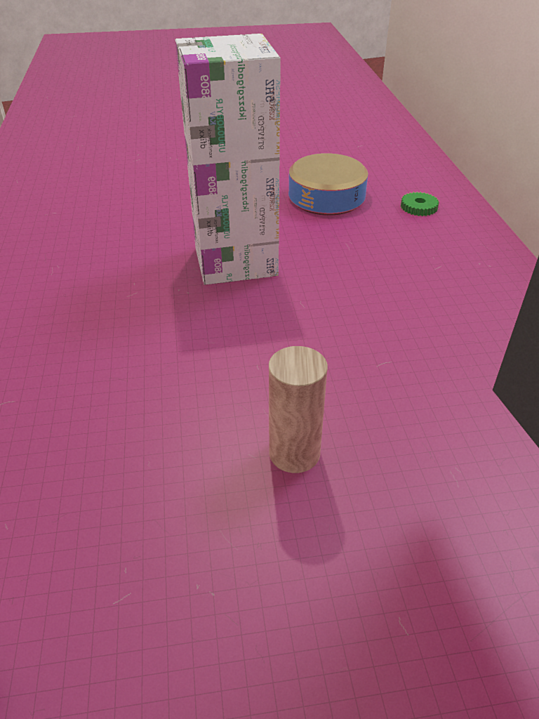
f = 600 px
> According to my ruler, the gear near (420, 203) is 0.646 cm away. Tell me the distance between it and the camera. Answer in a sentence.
I think there's been a mix-up: it looks like 0.646 m, not 0.646 cm.
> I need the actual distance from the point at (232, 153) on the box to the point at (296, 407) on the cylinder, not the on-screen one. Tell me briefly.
About 0.229 m.
